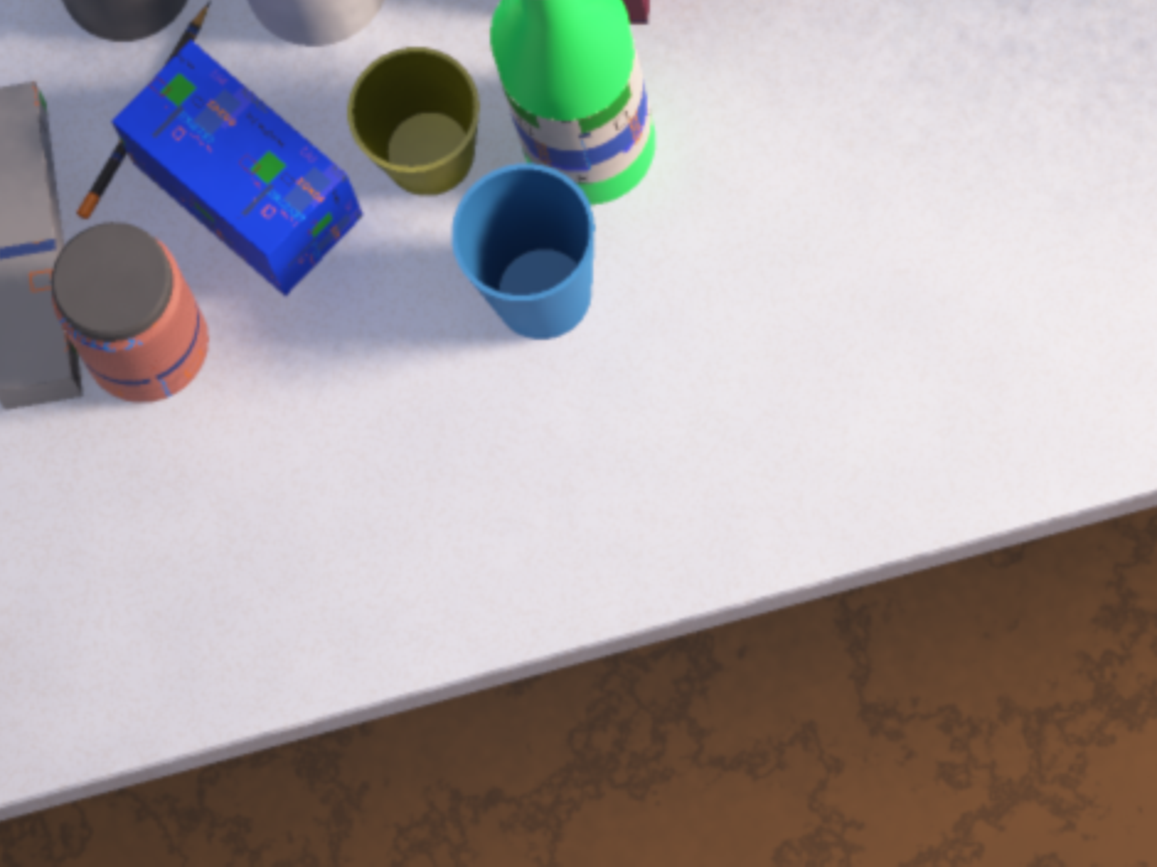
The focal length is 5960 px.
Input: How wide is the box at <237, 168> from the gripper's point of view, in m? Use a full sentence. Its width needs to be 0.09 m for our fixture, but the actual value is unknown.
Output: The width of the box at <237, 168> is 0.07 m.
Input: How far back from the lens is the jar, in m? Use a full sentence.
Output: The camera sees the jar at a depth of 3.24 m.
